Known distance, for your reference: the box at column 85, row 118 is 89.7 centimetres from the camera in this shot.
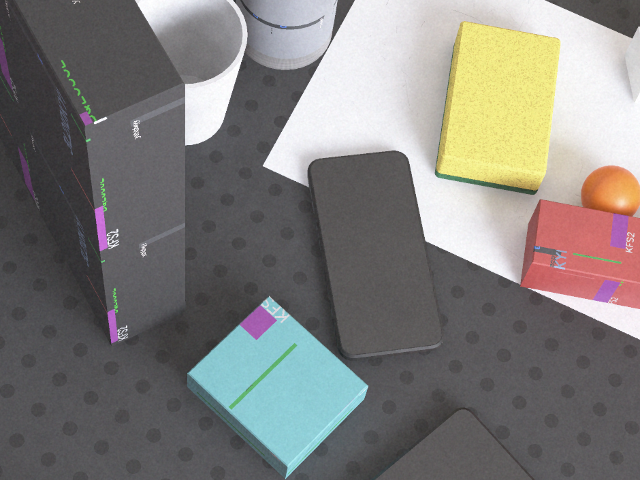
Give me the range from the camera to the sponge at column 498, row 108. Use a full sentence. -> The distance between the lens and the sponge at column 498, row 108 is 129.1 centimetres.
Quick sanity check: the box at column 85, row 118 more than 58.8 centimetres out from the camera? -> Yes.
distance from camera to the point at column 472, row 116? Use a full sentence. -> The point at column 472, row 116 is at a depth of 128.7 centimetres.
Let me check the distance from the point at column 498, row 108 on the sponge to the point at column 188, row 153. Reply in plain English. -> Straight-line distance, the point at column 498, row 108 on the sponge to the point at column 188, row 153: 25.9 centimetres.
